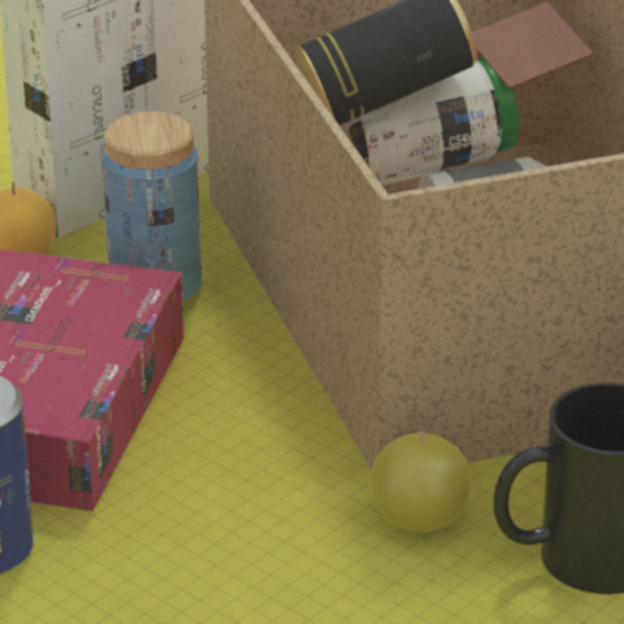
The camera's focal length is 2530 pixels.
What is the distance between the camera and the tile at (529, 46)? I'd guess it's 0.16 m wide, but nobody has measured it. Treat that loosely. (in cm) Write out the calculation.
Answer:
True size ≈ 7.2 cm
Opposite edges: (487, 61), (570, 28)
Apparent size = √((570 − 487)² + (61 − 28)²) = 89 px
Distance = focal length × true size / apparent size = 2530 × 7.2 / 89 = 204.7 cm
